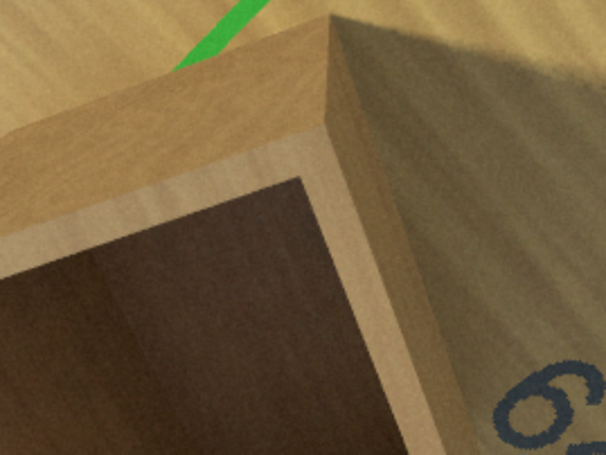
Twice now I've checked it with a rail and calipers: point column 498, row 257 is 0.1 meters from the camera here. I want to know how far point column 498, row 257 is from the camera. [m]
0.1 meters.
